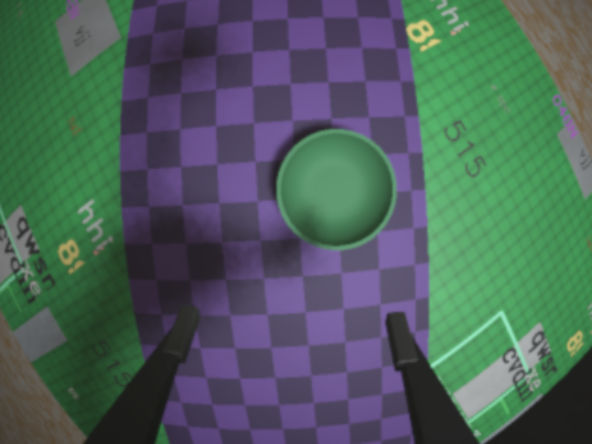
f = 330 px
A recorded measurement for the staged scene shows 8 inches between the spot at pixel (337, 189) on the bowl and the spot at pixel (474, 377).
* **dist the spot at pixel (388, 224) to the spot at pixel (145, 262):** 7 inches
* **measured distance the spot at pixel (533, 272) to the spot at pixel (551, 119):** 5 inches
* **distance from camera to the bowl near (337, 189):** 9 inches
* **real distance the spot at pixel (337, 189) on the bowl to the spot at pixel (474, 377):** 8 inches
